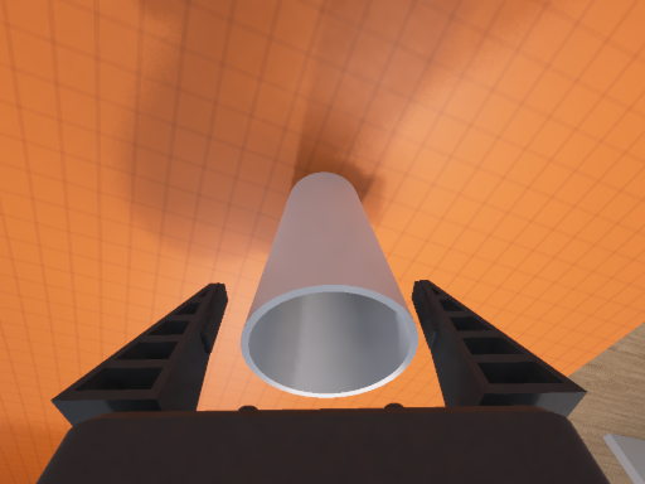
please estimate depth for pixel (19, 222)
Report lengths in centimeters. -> around 21.8 cm
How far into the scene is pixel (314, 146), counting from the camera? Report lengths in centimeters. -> around 19.2 cm
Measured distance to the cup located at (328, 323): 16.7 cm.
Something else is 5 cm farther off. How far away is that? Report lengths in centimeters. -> 21.7 cm
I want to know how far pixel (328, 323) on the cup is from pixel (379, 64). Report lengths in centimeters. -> around 13.7 cm
